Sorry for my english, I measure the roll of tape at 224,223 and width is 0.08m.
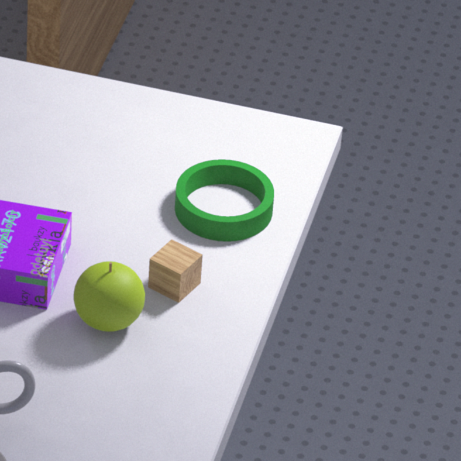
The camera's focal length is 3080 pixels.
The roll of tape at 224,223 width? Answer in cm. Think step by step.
True span = 8.0 cm (your figure)
There's nothing to calculate: the width is 8.0 cm.
